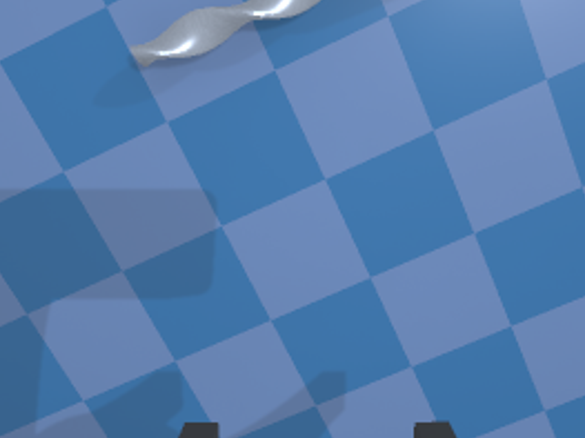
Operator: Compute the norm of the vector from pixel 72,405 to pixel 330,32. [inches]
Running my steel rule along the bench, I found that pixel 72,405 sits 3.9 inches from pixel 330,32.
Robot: From what you told me, 3.9 inches.
